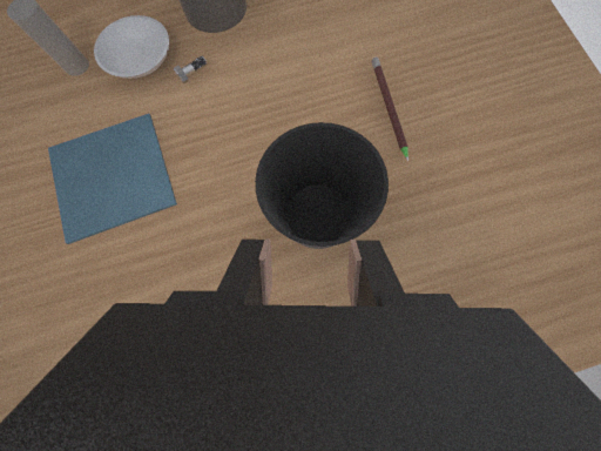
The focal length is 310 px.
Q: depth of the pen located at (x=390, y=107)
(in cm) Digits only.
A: 30.9
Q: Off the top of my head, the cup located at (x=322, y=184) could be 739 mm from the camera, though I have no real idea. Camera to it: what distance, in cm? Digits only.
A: 29.2
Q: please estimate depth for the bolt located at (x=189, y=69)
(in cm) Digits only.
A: 32.3
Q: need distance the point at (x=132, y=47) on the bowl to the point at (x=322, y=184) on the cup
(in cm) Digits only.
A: 26.6
